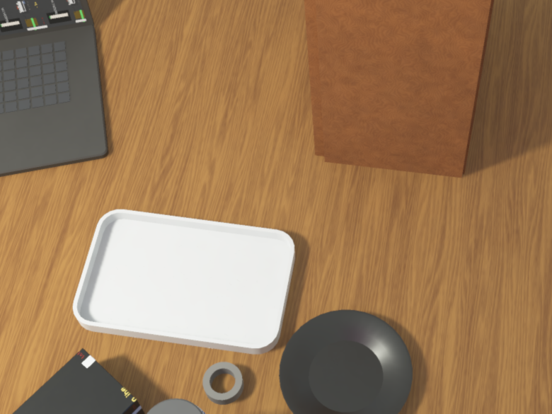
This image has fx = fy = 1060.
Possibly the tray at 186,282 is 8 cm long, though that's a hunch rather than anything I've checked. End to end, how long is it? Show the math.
Distance ≈ 137.6 cm
Edges: (84, 266), (287, 295)
Size in pixels = √((287 - 84)² + (295 - 266)²) = 205 px
True size = distance × size in pixels / focal length = 137.6 × 205 / 1060 = 26.6 cm
